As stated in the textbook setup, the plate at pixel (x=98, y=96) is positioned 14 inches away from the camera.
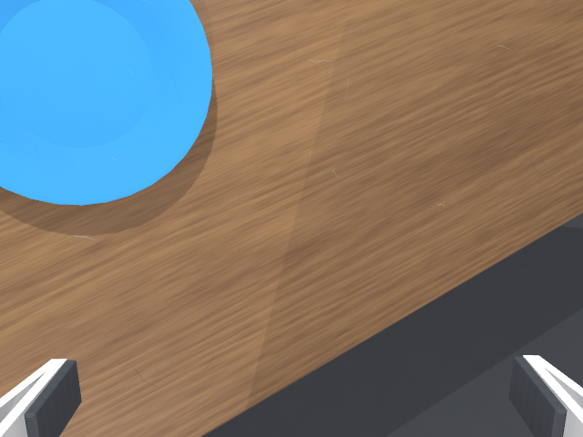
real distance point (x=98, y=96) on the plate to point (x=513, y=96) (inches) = 13.9
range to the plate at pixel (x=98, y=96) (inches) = 14
